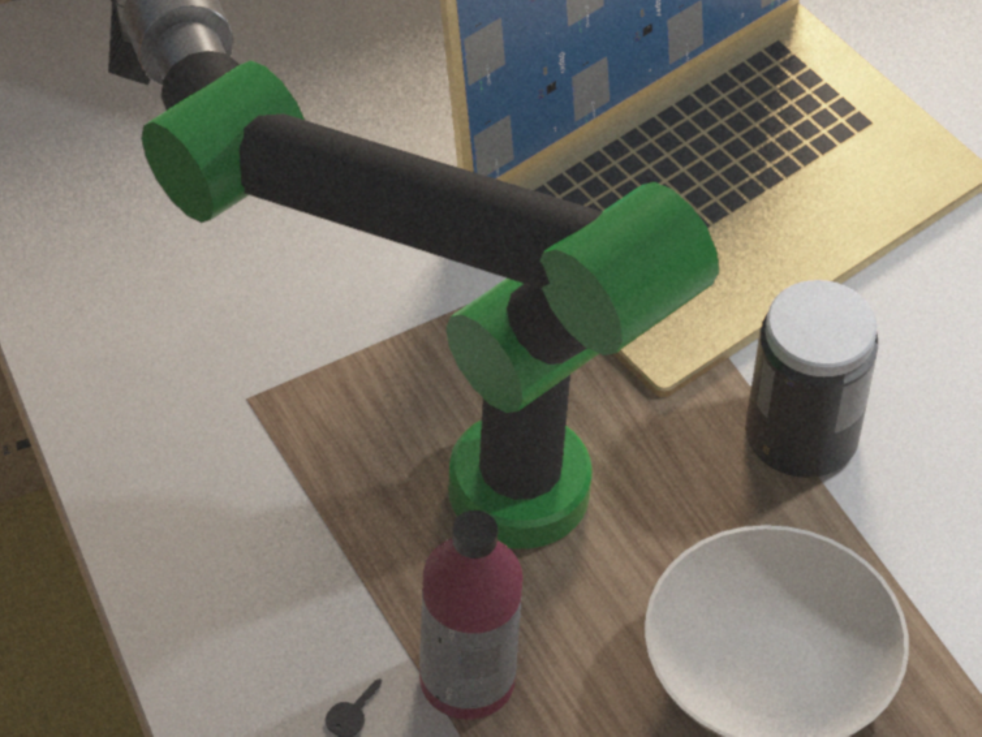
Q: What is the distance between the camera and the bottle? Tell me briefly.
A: The bottle has a depth from the camera of 2.3 metres.
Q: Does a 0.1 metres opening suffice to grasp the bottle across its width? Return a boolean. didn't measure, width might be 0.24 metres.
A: True
